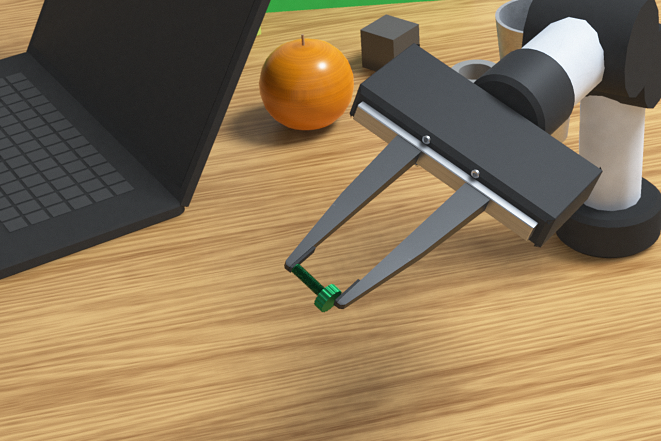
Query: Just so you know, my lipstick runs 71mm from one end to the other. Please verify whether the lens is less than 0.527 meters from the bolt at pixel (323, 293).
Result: No
